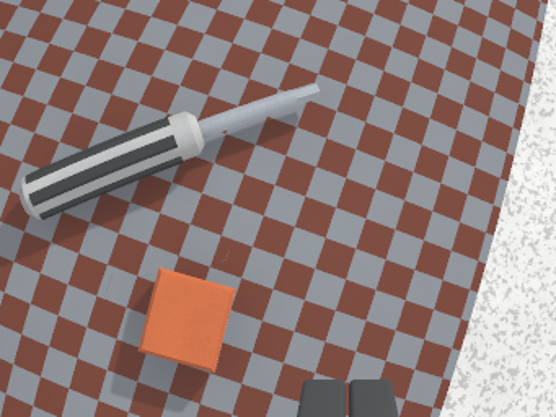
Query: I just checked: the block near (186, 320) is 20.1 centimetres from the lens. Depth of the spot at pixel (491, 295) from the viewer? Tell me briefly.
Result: 22.8 centimetres.
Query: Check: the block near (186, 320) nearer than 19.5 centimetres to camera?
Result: No
